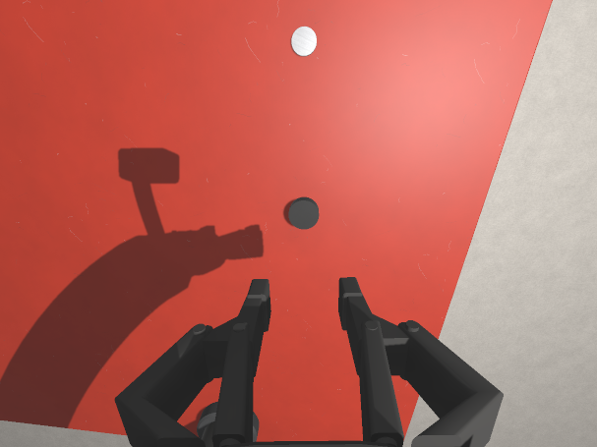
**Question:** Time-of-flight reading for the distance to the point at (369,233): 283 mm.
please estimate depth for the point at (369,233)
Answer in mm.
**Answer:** 283 mm

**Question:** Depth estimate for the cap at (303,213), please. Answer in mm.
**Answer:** 265 mm

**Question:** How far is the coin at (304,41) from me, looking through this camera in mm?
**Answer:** 228 mm

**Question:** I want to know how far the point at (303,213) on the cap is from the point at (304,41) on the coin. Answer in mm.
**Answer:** 147 mm

